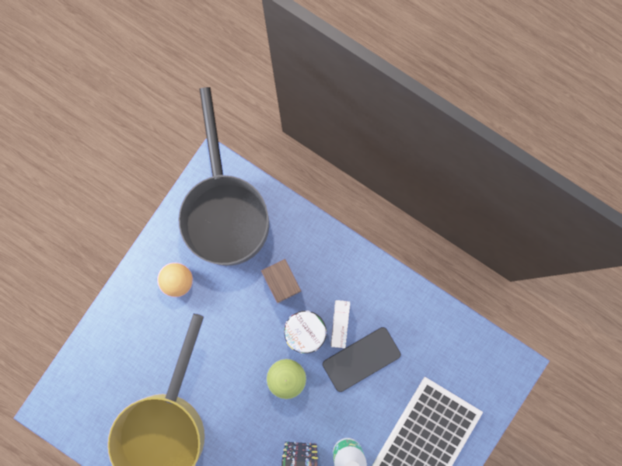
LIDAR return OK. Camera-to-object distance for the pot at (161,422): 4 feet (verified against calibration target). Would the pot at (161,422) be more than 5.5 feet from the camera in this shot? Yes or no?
no
